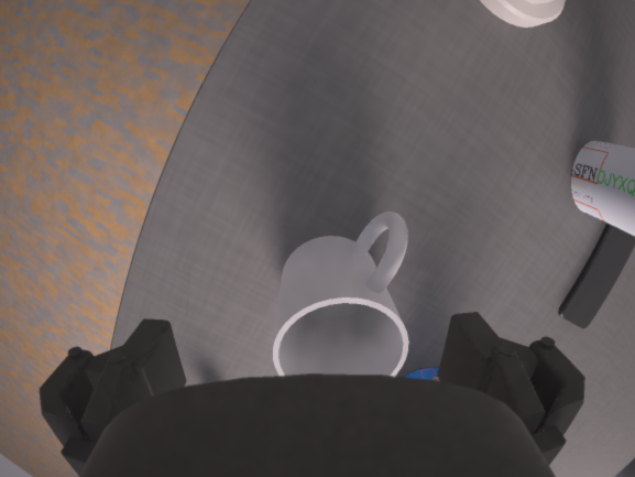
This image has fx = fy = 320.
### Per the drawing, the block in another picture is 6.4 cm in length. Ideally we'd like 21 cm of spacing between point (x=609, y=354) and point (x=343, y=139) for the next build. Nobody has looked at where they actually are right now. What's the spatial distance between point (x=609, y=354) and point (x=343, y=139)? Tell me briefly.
Roughly 46.6 cm.

